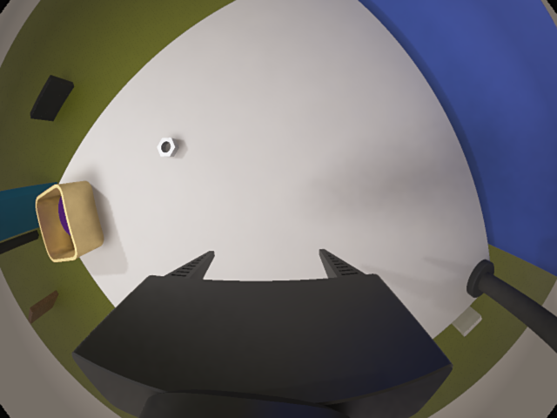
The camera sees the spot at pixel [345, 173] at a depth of 27 centimetres.
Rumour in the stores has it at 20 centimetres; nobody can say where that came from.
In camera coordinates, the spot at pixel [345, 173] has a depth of 27 centimetres.
